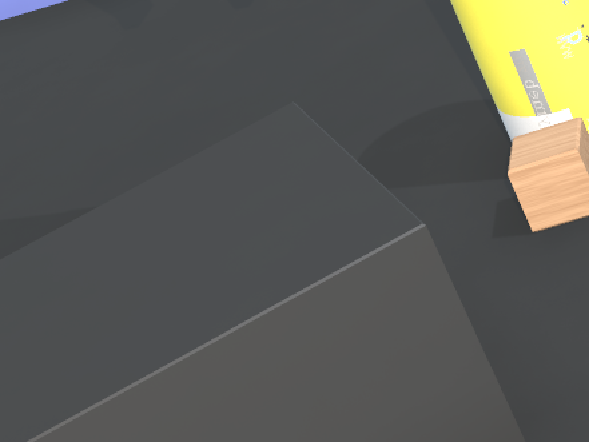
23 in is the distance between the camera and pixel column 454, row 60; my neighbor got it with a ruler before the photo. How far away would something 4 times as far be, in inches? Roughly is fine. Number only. 92
